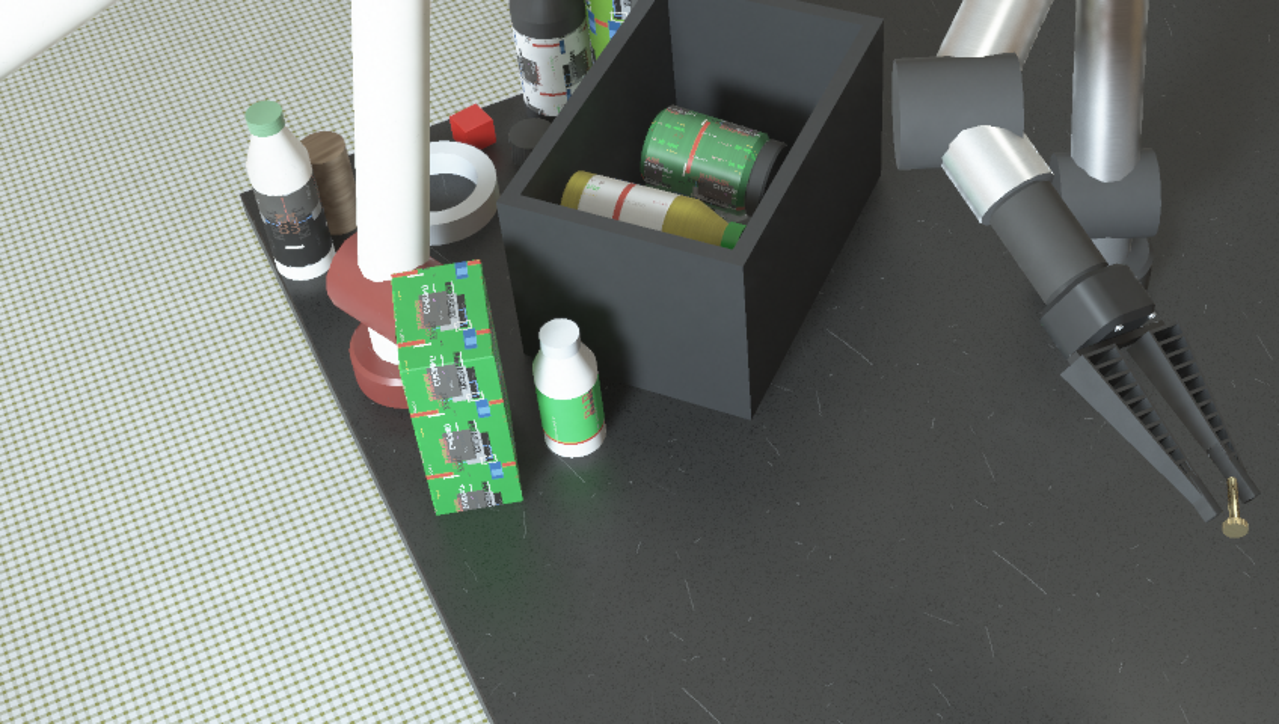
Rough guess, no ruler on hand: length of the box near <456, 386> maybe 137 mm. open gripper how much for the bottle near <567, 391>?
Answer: It's about 45 mm across.
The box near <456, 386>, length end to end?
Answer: 189 mm.
